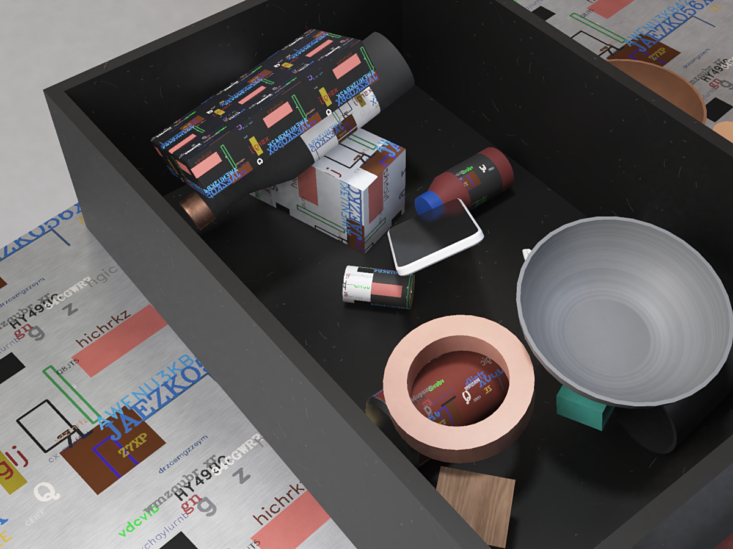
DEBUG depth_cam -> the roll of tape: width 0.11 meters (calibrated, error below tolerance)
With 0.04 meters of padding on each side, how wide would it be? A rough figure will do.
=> 0.19 meters
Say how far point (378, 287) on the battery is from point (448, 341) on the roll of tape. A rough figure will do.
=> approximately 0.14 meters
